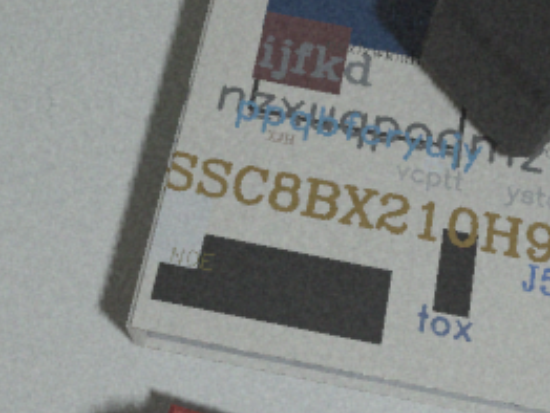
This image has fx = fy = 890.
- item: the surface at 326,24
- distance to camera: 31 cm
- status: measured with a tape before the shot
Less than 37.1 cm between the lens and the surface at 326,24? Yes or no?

yes

